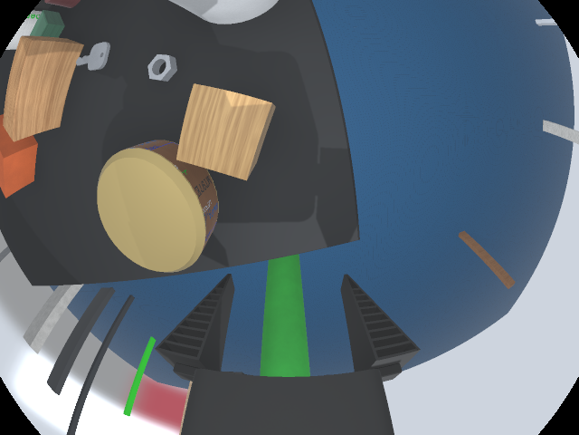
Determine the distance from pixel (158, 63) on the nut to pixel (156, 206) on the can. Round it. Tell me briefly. ~9 cm
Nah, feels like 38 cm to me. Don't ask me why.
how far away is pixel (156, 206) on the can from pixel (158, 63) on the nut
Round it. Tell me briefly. Just about 9 cm.
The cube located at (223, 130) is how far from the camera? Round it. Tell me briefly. Somewhere near 8 cm.
